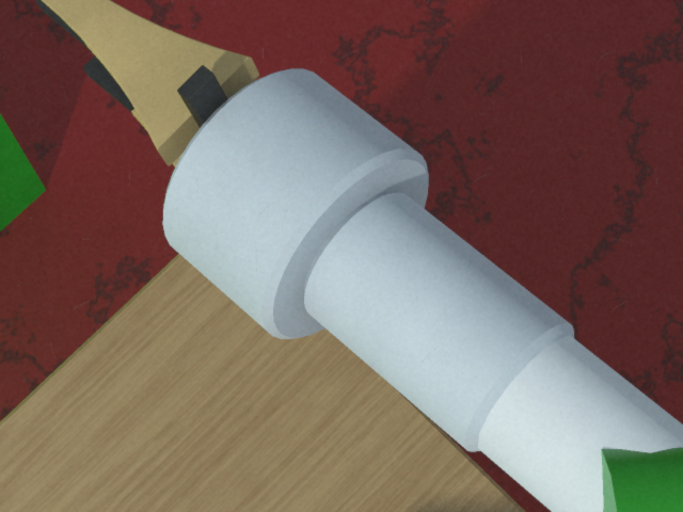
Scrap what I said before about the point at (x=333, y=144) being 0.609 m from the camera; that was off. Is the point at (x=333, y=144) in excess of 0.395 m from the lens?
yep
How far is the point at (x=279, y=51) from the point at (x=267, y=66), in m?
0.02 m
